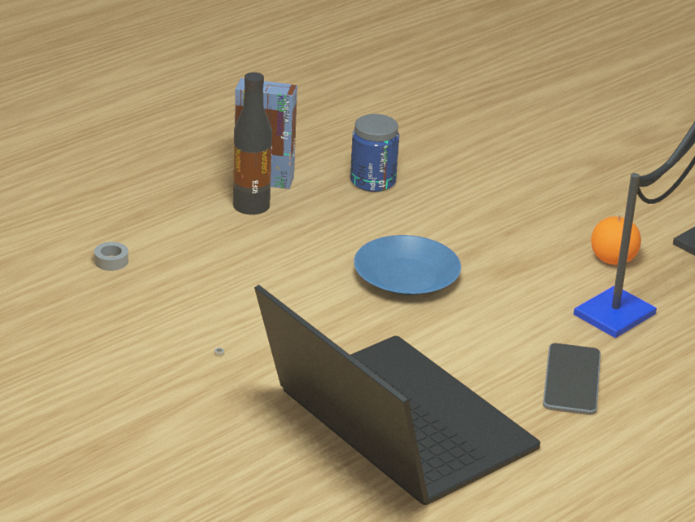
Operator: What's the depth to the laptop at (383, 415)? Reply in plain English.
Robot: The laptop at (383, 415) has a depth from the camera of 2.36 metres.
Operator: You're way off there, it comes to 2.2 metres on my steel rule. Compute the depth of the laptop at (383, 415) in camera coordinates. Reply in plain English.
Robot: The distance from the camera to the laptop at (383, 415) is 2.2 metres.
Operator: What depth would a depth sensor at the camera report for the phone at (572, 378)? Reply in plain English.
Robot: In camera coordinates, the phone at (572, 378) has a depth of 2.47 metres.
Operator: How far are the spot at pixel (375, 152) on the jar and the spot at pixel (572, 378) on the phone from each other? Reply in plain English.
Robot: In the real scene, the spot at pixel (375, 152) on the jar and the spot at pixel (572, 378) on the phone are separated by 0.54 metres, point to point.
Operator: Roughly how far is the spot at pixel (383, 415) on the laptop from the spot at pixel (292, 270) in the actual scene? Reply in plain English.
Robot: As the crow flies, the spot at pixel (383, 415) on the laptop to the spot at pixel (292, 270) is 0.52 metres.
